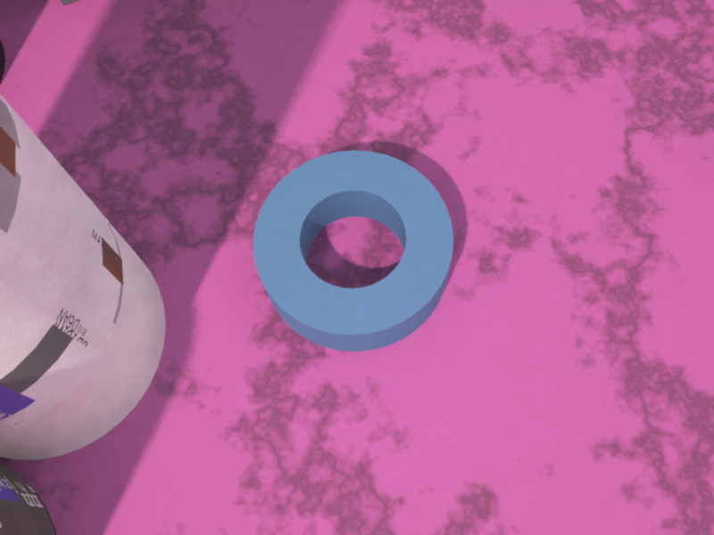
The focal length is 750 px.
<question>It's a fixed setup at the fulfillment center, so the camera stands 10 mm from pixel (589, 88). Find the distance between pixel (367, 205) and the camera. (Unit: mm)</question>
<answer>The camera is 238 mm from pixel (367, 205).</answer>
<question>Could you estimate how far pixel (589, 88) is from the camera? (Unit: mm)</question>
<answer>That 10 mm doesn't fit this picture. I'd estimate 261 mm.</answer>
